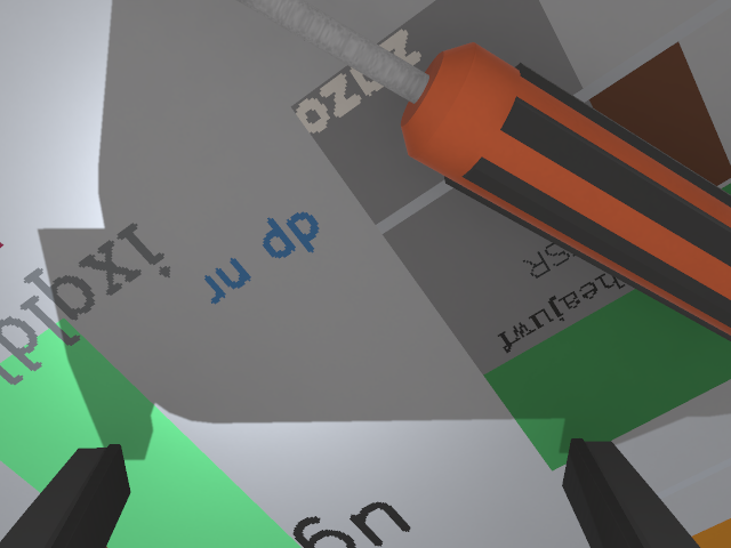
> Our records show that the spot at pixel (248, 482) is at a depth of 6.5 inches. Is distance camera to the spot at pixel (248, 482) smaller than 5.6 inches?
no
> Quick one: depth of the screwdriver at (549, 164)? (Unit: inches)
4.1
